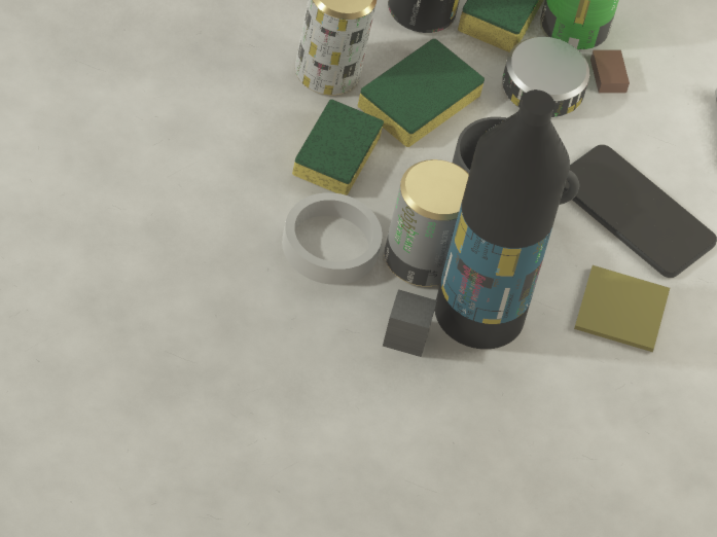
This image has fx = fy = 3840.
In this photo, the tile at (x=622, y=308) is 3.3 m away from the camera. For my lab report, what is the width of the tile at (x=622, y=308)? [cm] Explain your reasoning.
Distance from the camera ≈ 330.0 cm (as stated)
Endpoints: (583, 297), (660, 319)
Apparent size = √((660 − 583)² + (319 − 297)²) = 80 px
Actual size = distance from the camera × apparent size / focal length = 330.0 × 80 / 3840 = 6.9 cm
